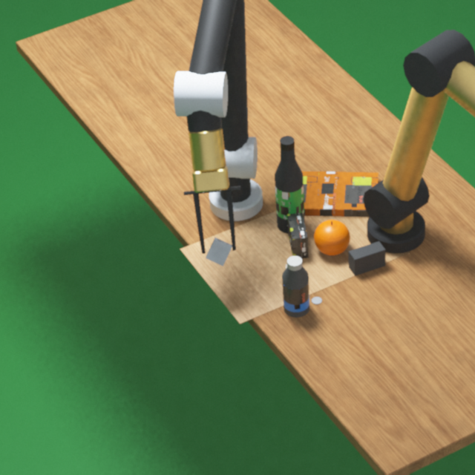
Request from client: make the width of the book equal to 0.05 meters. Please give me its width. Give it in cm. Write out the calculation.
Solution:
Distance from the camera ~ 371.5 cm
Opposite edges: (303, 194), (364, 194)
Size in the image = 364 - 303 = 61 px
Focal length ~ 1700 px
Actual size = distance from the camera * size in the image / focal length = 371.5 * 61 / 1700 = 13.3 cm
